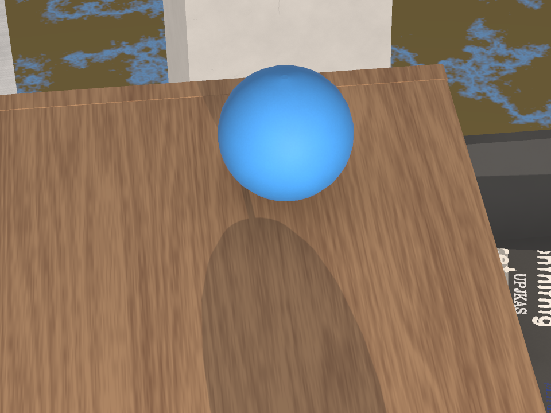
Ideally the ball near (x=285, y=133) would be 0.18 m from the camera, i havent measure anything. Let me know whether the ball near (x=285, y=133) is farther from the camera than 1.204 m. no
